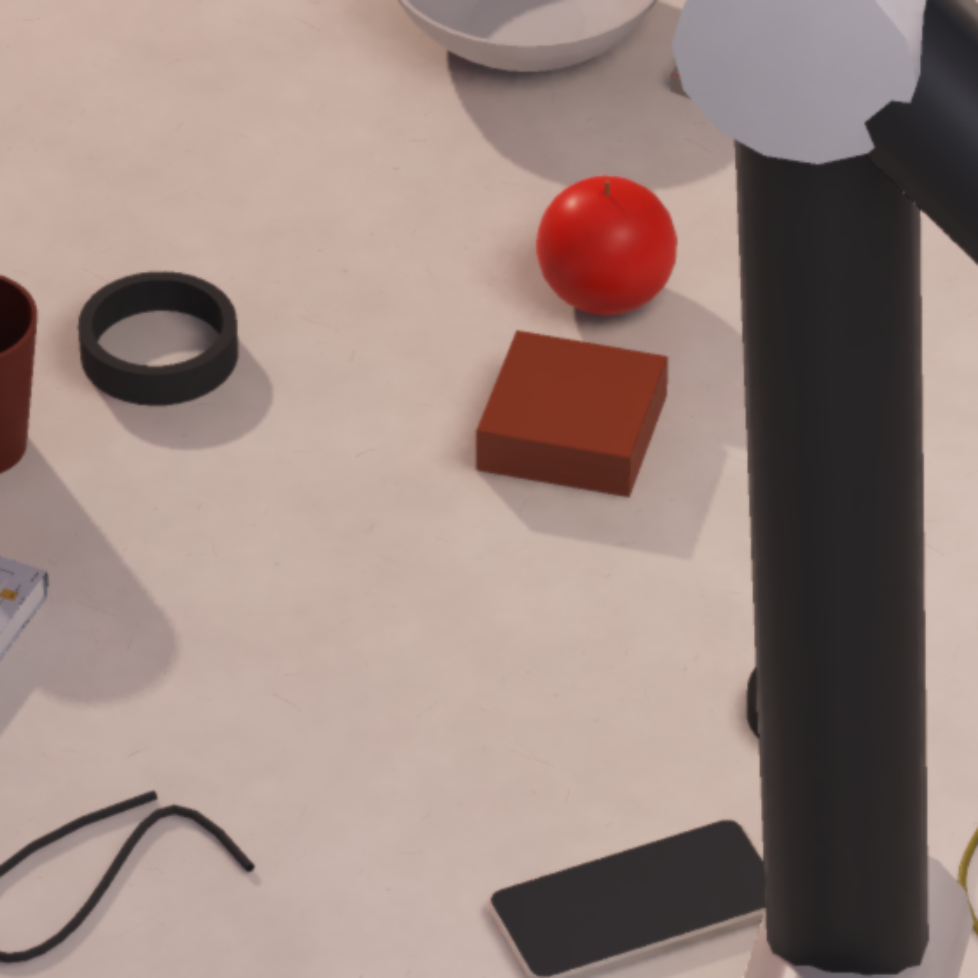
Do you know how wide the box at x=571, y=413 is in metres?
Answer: 0.1 m
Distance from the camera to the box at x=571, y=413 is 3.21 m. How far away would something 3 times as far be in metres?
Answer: 9.63 m
